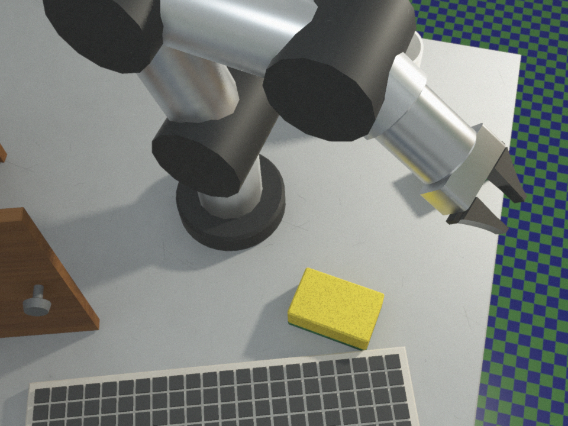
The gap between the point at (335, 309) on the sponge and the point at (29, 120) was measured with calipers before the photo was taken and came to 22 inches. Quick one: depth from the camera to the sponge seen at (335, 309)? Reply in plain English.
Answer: The depth of the sponge seen at (335, 309) is 34.5 inches.
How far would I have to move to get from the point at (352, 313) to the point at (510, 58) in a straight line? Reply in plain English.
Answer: The direct distance between the point at (352, 313) and the point at (510, 58) works out to 20.4 inches.
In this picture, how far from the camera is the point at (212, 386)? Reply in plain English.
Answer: The camera is separated from the point at (212, 386) by 33.7 inches.
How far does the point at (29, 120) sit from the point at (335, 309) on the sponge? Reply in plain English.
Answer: The 3D distance between the point at (335, 309) on the sponge and the point at (29, 120) comes to 22 inches.
